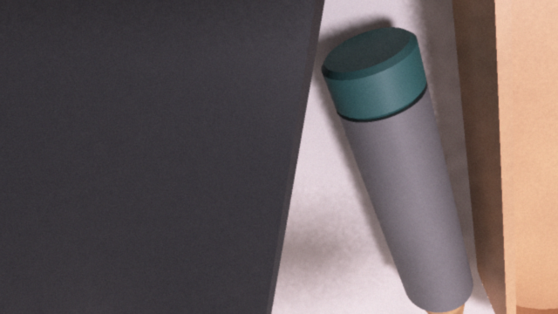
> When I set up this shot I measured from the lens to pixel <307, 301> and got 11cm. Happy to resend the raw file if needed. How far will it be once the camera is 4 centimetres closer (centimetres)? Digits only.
7
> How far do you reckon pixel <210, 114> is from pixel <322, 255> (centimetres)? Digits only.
7.4
